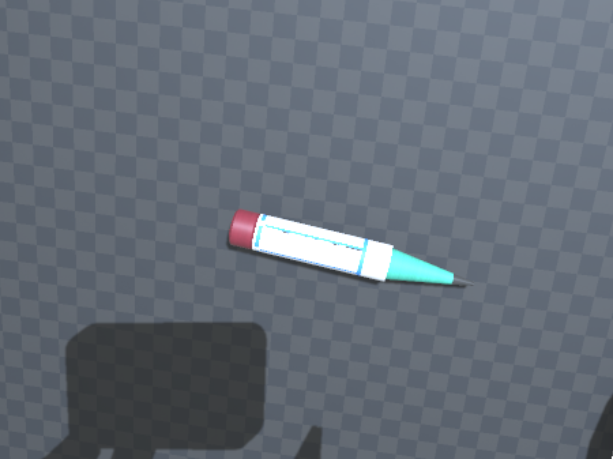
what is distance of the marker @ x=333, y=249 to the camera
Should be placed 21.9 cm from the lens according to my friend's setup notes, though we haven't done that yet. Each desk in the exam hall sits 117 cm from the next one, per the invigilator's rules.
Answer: 26.5 cm
